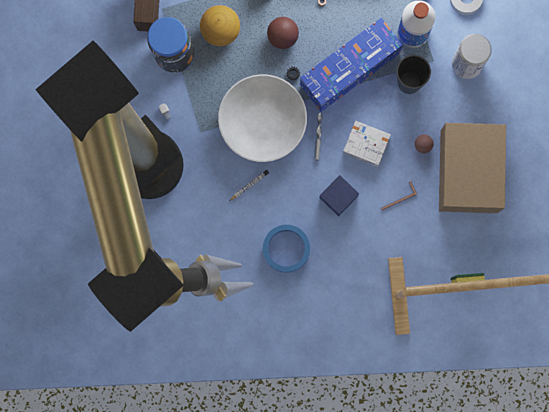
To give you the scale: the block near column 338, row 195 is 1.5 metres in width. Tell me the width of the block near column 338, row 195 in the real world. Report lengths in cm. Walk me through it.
1.5 metres can't be right, so I'll go by the picture.
Distance from the camera ≈ 235.7 cm
Edges: (328, 206), (349, 184)
Apparent span = √((349 - 328)² + (206 - 184)²) = 30 px
Focal length ≈ 1150 px
Physical span = distance from the camera × apparent span / focal length = 235.7 × 30 / 1150 = 6.1 cm
